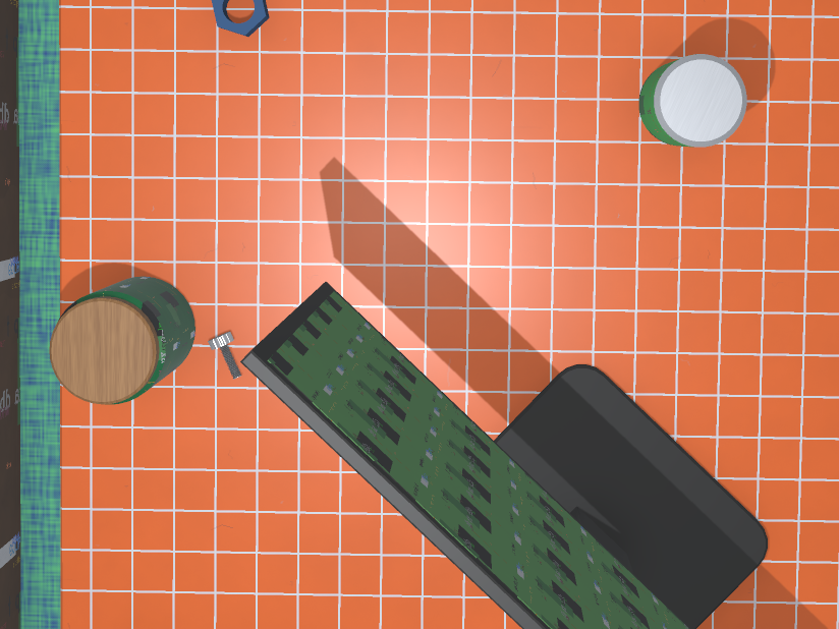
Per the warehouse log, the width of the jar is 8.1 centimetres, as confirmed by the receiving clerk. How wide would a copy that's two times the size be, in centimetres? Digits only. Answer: 16.2
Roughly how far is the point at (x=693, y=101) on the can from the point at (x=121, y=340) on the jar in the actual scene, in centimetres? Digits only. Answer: 43.9
